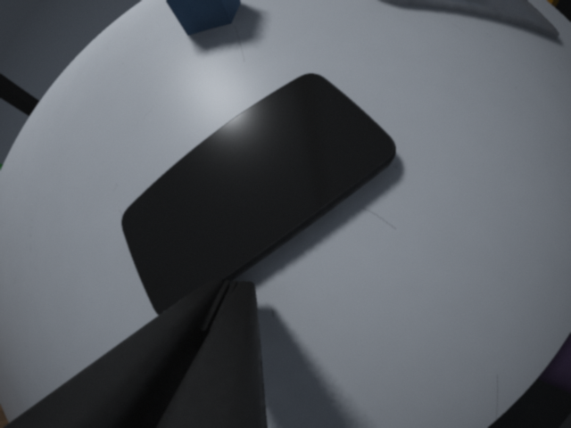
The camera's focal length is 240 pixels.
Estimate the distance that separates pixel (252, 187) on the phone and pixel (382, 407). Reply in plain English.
Looks like 11.9 cm.
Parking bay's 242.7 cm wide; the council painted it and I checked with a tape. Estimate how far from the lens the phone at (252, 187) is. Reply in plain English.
It's about 10.2 cm away.
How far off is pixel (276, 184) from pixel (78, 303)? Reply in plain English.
That's roughly 16.9 cm.
